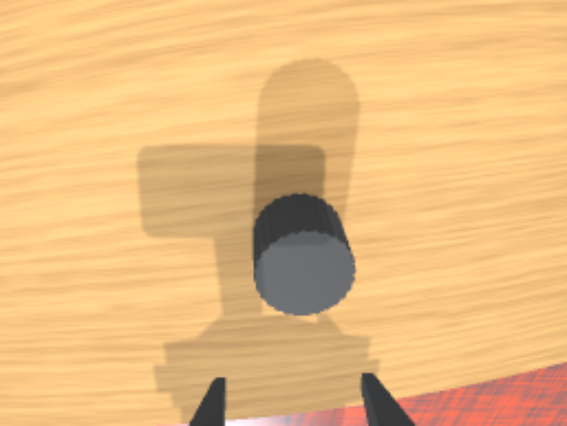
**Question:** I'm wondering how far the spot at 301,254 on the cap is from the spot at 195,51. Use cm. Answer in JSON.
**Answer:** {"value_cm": 7.2}

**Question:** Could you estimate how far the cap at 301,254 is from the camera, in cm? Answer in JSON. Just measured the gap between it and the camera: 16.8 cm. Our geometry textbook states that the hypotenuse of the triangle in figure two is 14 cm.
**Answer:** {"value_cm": 16.8}

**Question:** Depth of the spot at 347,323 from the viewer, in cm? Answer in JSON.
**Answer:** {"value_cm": 21.7}

